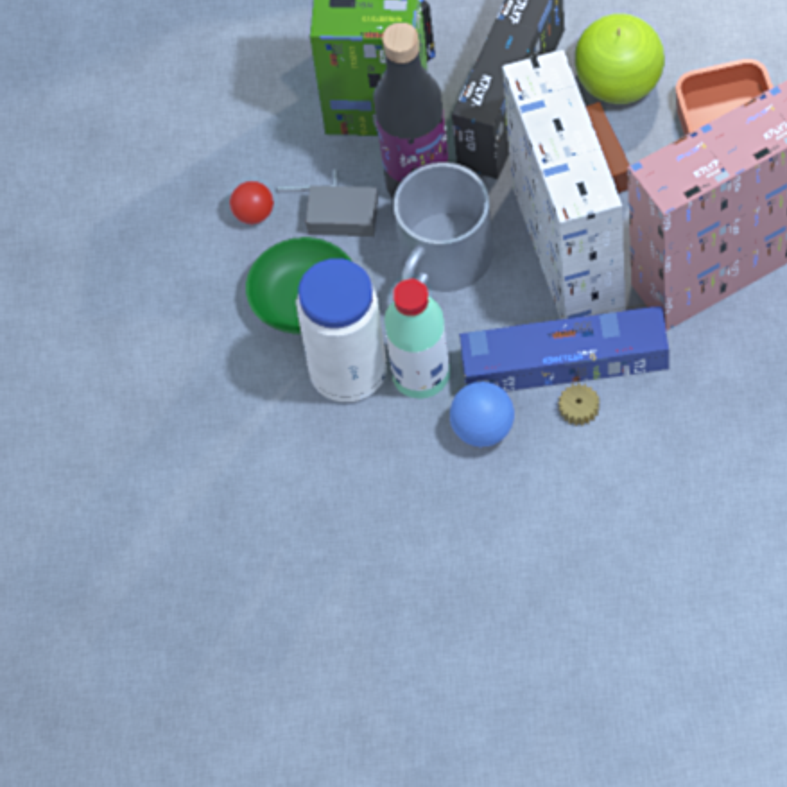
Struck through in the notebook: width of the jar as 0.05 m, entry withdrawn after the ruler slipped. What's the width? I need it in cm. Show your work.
Depth ≈ 323.0 cm
Opposite edges: (304, 336), (378, 324)
Apparent size = √((378 - 304)² + (336 - 324)²) = 75 px
Focal length ≈ 3760 px
Real size = depth · apparent size / focal length = 323.0 · 75 / 3760 = 6.4 cm
